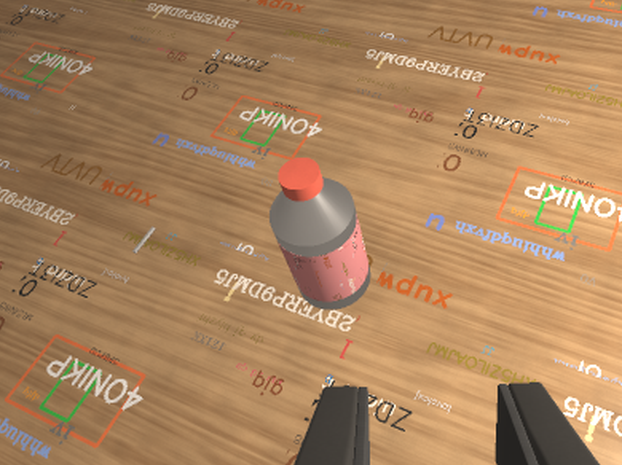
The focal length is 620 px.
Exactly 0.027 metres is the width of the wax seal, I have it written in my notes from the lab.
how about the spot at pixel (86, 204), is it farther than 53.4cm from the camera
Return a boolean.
true
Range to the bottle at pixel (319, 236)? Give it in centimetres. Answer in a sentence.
The z-distance from the camera to the bottle at pixel (319, 236) is 45.5cm.
